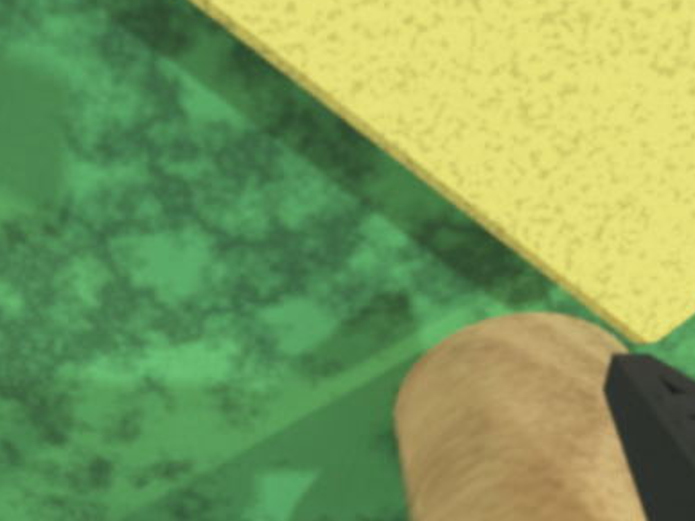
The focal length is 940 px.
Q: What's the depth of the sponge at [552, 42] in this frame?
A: approximately 0.106 m
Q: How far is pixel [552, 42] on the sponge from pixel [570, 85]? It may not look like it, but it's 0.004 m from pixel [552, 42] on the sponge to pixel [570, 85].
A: 0.004 m
